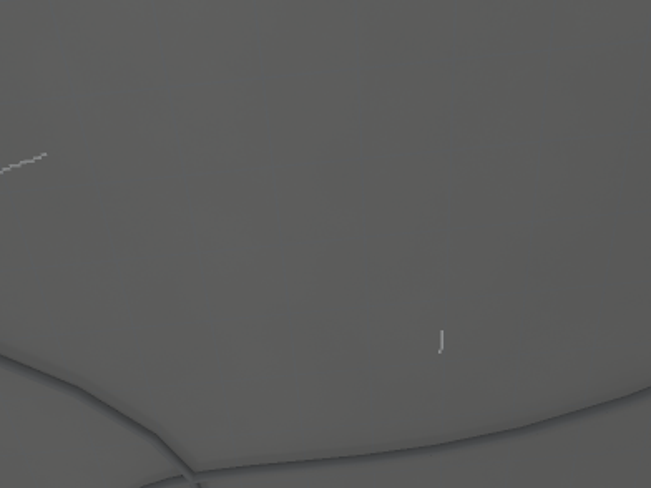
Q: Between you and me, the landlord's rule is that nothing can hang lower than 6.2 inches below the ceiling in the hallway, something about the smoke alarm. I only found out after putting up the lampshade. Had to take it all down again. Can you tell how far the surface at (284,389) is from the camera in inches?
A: 8.1
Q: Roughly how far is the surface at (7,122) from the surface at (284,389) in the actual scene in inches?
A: 4
